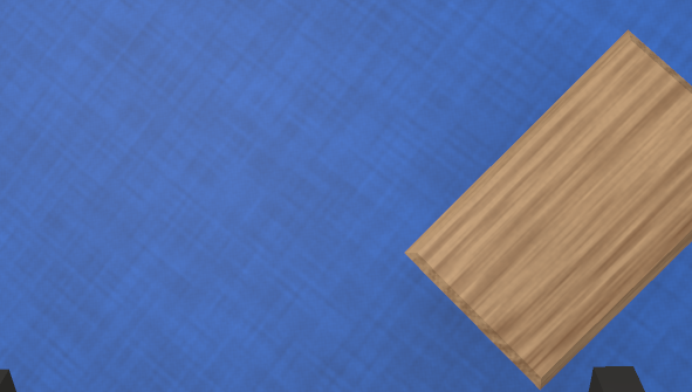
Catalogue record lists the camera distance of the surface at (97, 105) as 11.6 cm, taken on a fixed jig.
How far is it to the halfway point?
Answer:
5.8 cm
